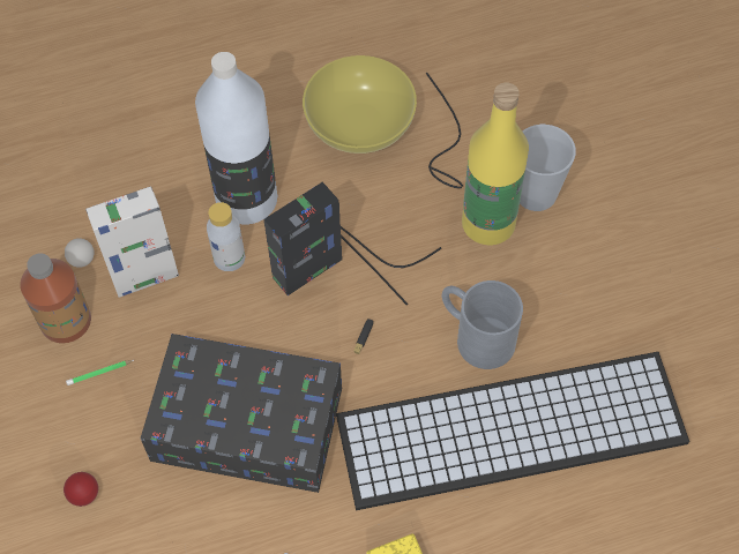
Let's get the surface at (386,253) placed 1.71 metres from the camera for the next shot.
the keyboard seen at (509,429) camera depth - 1.67 metres
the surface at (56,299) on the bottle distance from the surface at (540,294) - 0.64 metres
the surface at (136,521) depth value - 1.64 metres
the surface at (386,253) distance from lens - 1.82 metres
